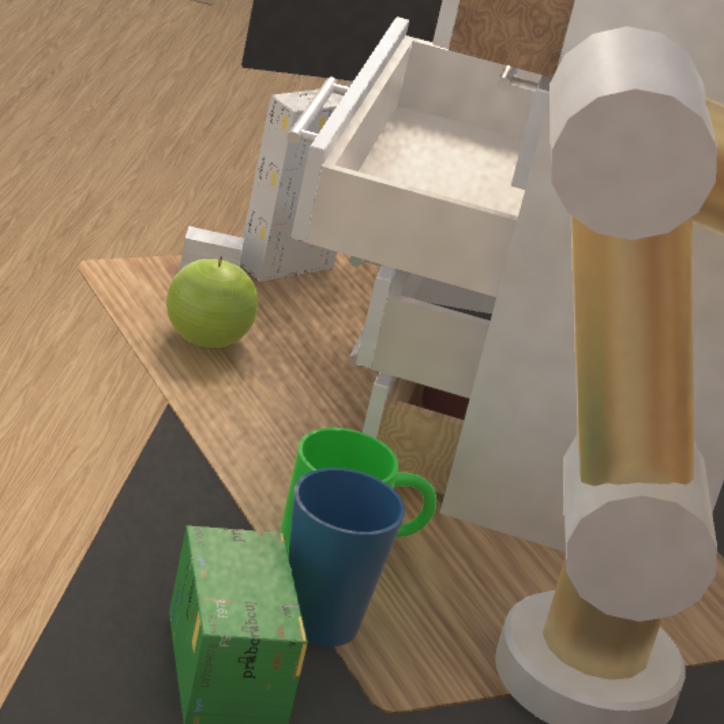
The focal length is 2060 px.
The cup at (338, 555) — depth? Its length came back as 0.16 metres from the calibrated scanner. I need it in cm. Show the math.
True size = 16.0 cm (your figure)
Edge pixels: (336, 645), (352, 470)
Size in pixels = √((352 − 336)² + (645 − 470)²) = 176 px
Depth = focal length × true size / size in pixels = 2060 × 16.0 / 176 = 187.3 cm
